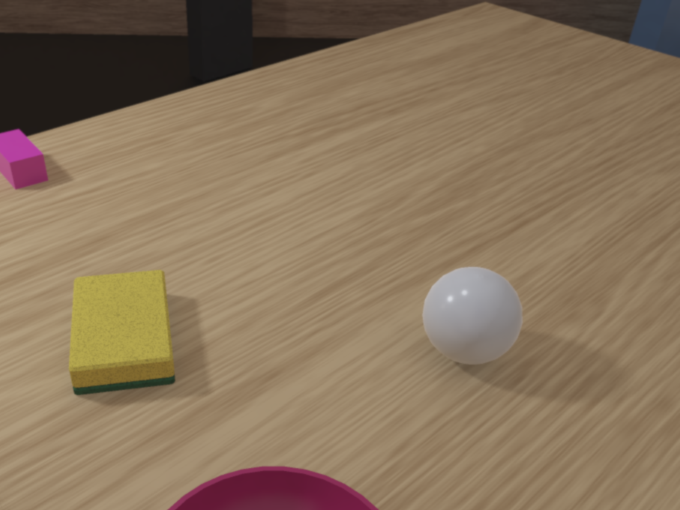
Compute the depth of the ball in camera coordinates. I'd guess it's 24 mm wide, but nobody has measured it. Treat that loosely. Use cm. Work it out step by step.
True size ~ 6.4 cm
Edge pixels: (423, 315), (522, 315)
Size in the image = 522 - 423 = 99 px
Focal length ~ 730 px
Depth = focal length * true size / size in the image = 730 * 6.4 / 99 = 47.2 cm
